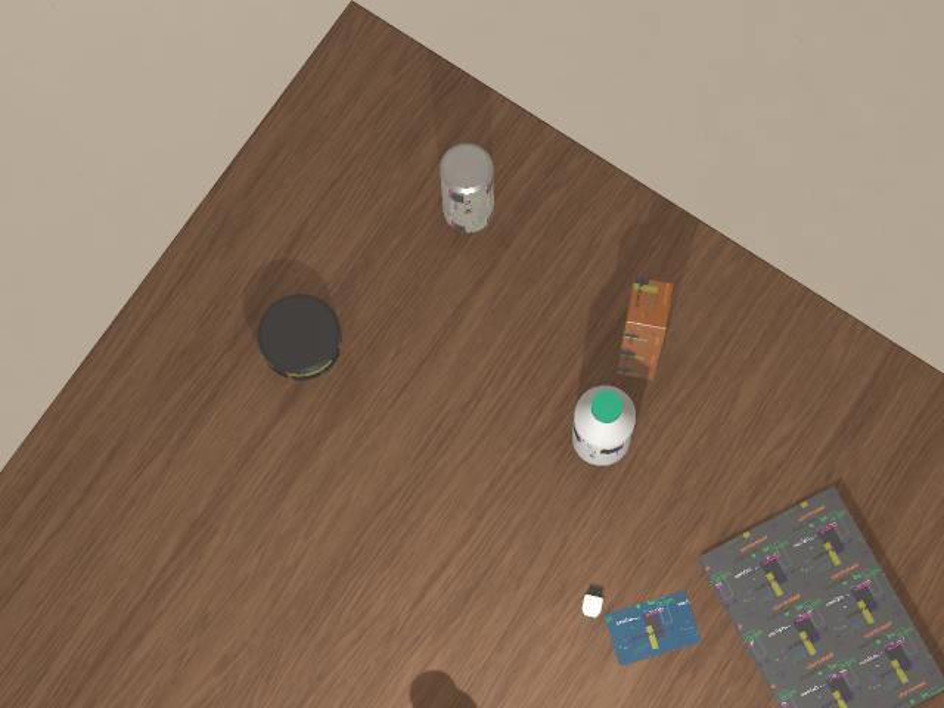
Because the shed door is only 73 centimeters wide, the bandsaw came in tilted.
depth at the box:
220 centimeters
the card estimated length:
8 centimeters
